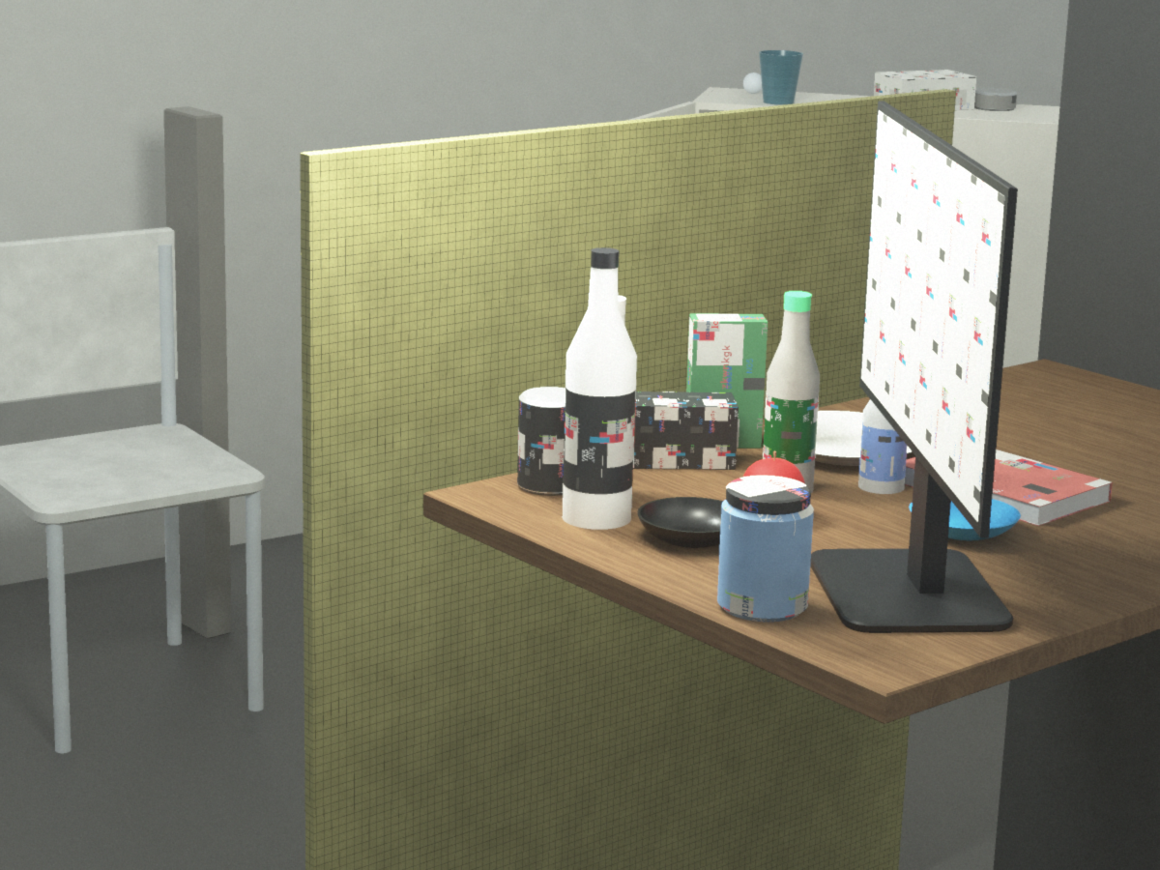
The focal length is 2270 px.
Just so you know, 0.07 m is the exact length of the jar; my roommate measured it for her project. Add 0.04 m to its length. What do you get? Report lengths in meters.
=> 0.11
